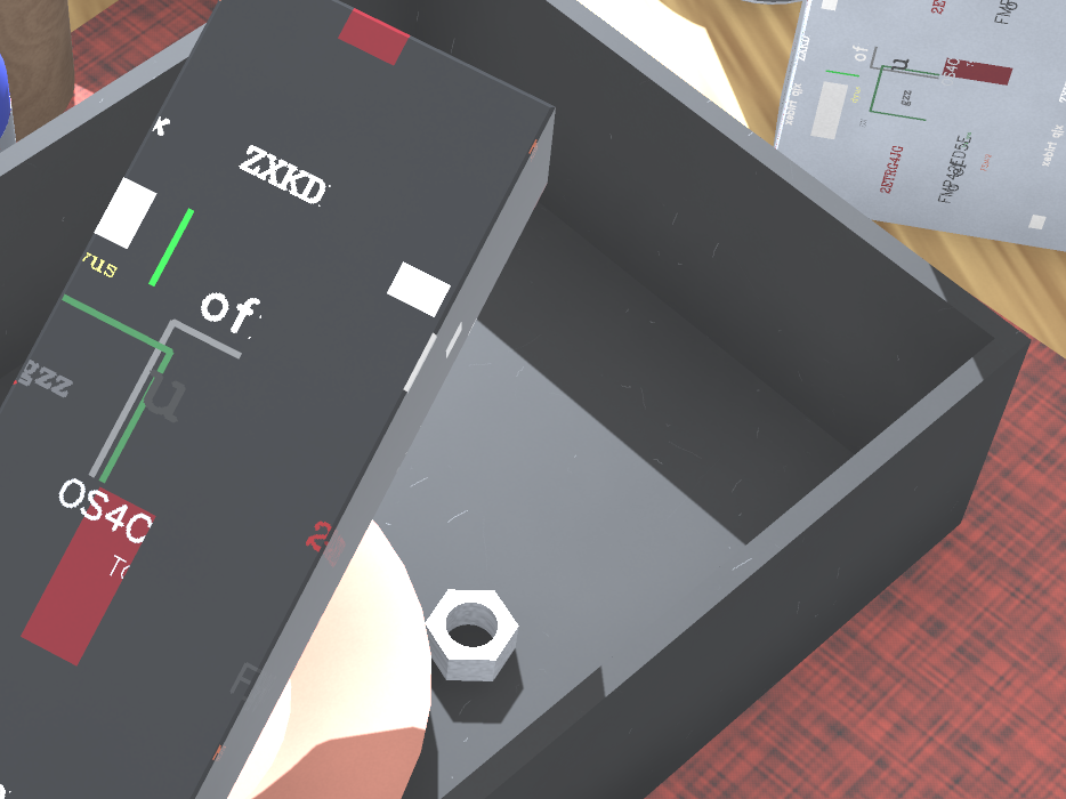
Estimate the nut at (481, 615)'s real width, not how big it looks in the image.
I'd say 0.8 inches.

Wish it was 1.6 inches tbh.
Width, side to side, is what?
About 0.8 inches across.

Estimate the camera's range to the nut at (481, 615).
24.2 inches or so.

